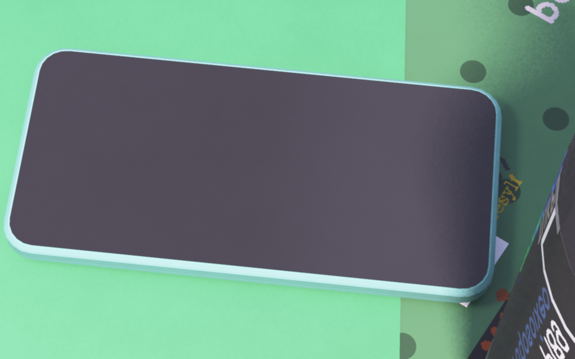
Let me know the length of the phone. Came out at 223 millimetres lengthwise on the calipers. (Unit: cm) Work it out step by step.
Actual size = 22.3 cm (from the question)
So the length is 22.3 cm.
